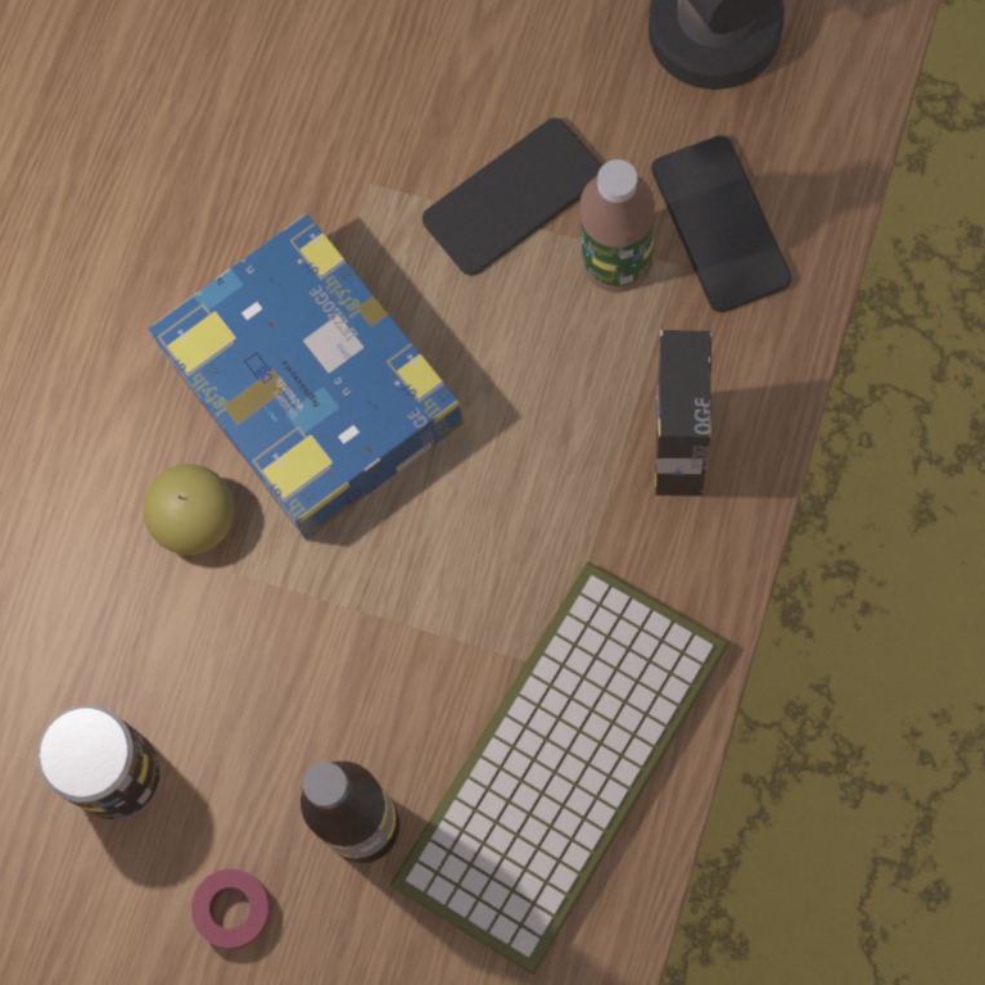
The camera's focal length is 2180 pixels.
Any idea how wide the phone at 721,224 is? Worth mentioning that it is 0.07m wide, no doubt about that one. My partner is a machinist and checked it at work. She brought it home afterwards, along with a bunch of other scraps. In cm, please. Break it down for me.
Real span ≈ 7.0 cm (your figure)
So the width is 7.0 cm.
